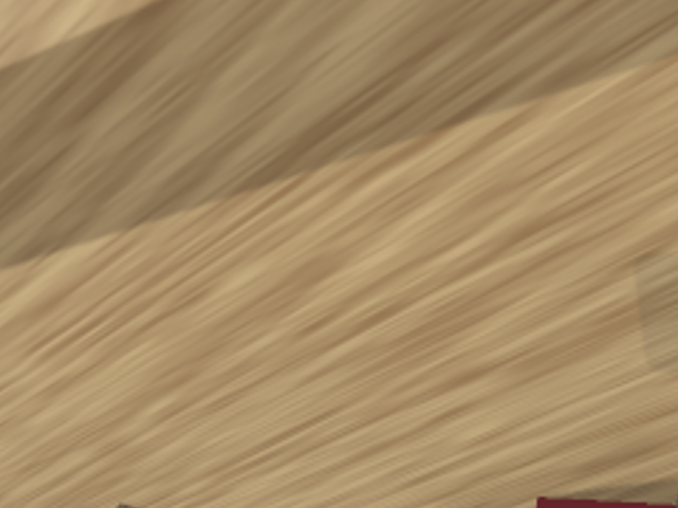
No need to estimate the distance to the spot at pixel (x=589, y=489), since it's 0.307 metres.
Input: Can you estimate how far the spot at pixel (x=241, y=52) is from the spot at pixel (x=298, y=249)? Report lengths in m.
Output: 0.057 metres
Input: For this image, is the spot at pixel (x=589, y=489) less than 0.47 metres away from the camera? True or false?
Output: true
